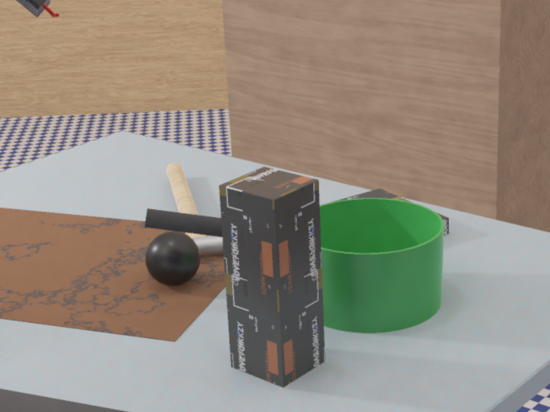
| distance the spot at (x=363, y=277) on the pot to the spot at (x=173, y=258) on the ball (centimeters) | 24.8 |
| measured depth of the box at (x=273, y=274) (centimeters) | 111.7 |
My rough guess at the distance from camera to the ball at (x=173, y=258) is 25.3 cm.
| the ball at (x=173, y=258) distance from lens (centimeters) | 135.9 |
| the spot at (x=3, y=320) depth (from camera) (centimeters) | 133.2 |
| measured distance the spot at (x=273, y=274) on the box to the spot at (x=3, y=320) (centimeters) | 38.4 |
